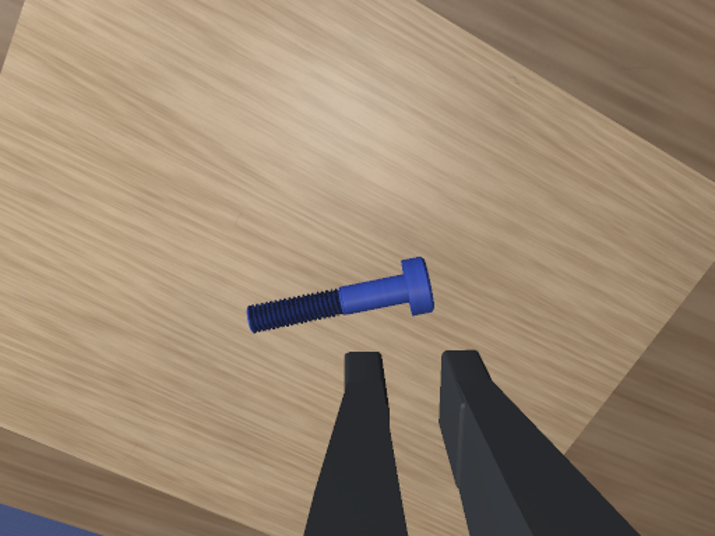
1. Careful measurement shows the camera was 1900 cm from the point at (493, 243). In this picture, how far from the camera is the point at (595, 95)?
Roughly 22.4 cm.
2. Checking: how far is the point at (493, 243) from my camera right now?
It looks closer to 24.3 cm, so I'd double-check that 1900 cm.
